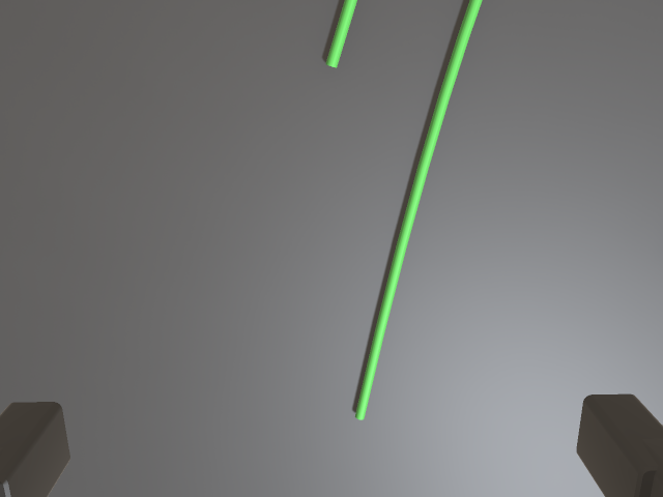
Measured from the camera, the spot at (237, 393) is 29cm away.
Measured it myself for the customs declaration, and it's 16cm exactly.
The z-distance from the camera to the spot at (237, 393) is 16cm.
